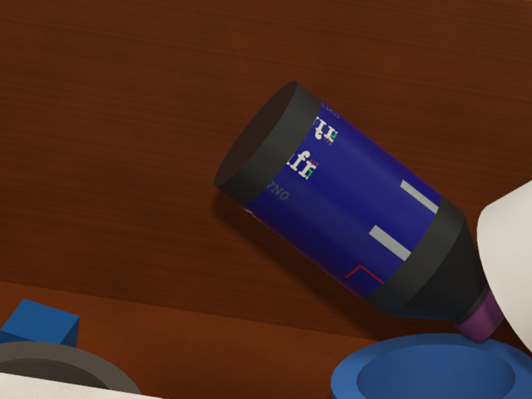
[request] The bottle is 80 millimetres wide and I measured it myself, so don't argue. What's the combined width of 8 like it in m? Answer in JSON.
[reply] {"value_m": 0.64}
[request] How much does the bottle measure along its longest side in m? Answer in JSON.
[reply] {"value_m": 0.2}
